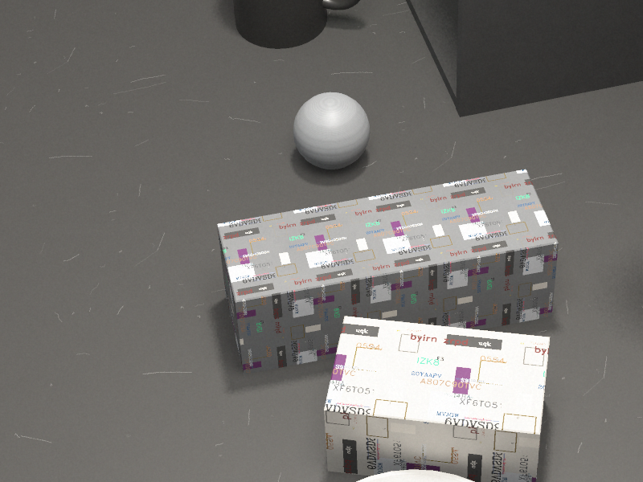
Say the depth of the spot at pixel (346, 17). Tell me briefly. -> 1.34 m from the camera.
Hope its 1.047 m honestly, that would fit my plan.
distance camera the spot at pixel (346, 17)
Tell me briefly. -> It's 1.34 m away.
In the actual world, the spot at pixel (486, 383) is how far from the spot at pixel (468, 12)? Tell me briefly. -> Looks like 0.316 m.
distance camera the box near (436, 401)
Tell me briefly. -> 0.978 m or so.
